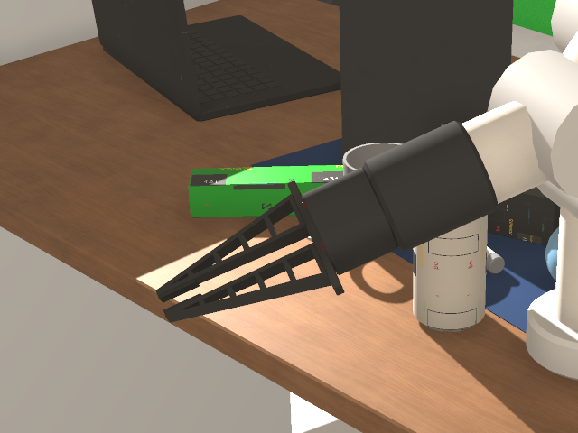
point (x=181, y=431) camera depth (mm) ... 2309
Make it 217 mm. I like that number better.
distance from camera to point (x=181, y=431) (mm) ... 2309
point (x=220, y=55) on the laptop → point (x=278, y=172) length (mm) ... 446
